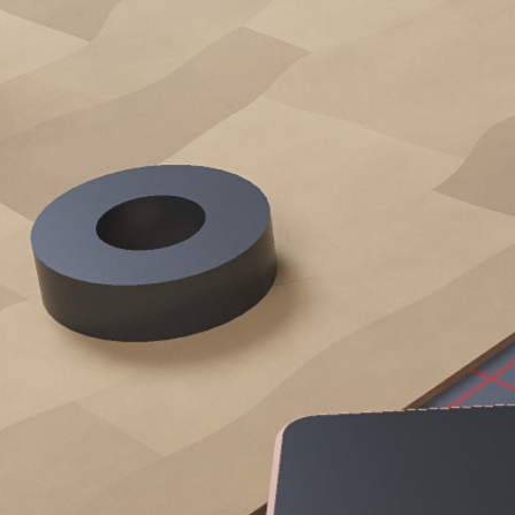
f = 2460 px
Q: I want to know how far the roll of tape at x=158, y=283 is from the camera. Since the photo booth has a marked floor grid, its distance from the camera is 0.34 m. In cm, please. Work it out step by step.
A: Depth = 34.0 cm (given)
No estimate is needed, so the answer is 34.0 cm.
